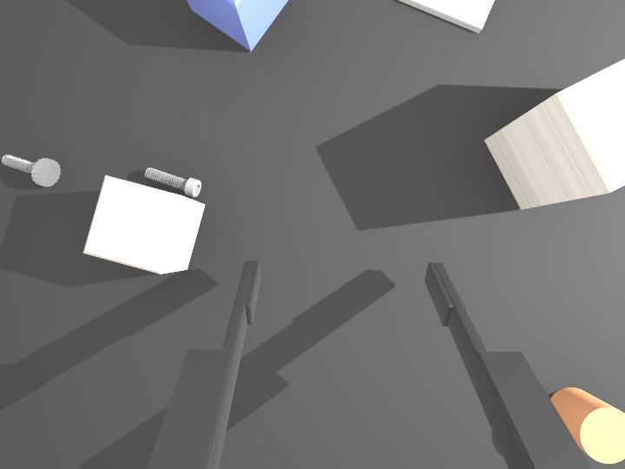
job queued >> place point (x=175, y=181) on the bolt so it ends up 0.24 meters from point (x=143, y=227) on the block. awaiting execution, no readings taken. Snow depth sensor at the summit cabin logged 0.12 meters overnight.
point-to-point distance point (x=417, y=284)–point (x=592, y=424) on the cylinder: 0.1 meters.
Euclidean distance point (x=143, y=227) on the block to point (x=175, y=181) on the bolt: 0.04 meters.
